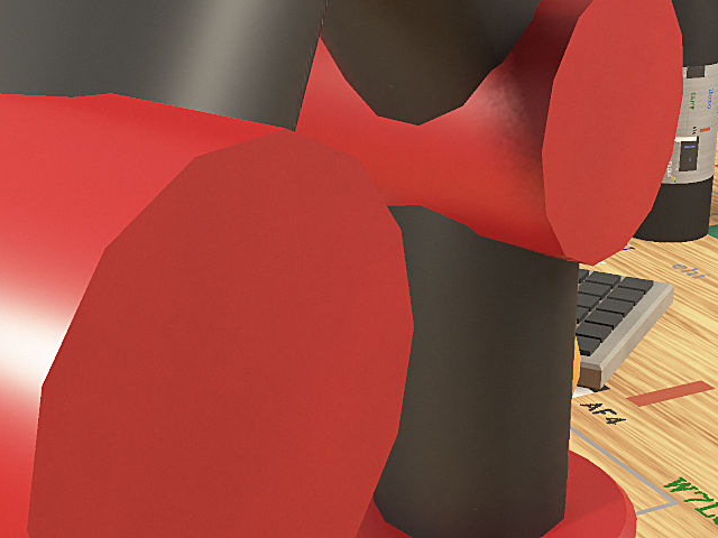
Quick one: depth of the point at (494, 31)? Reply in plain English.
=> About 43.1 centimeters.
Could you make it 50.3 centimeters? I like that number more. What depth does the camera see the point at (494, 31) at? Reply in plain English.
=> 43.1 centimeters from the camera.
